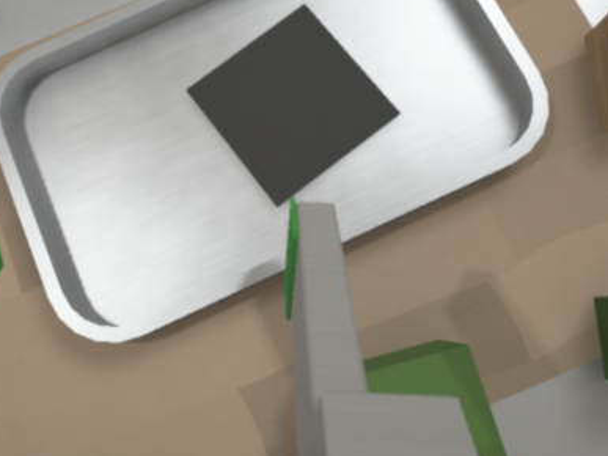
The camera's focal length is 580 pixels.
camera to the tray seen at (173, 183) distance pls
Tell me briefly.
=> 27.3 centimeters from the camera.
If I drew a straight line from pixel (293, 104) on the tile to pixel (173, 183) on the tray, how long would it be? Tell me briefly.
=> Roughly 6.9 centimeters.
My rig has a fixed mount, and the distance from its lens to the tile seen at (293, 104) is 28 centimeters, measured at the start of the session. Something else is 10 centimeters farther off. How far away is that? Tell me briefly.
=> Going by the figure you gave, it's 38 centimeters.
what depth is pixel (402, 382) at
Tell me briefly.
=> The camera is 22 centimeters from pixel (402, 382).
